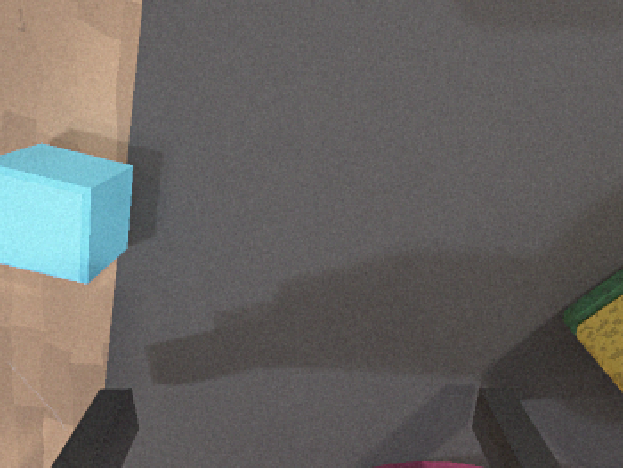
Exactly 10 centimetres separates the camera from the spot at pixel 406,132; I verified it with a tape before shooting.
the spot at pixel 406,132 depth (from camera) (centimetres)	10
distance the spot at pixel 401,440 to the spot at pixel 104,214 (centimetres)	10.4
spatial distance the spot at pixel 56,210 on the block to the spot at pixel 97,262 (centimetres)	1.5
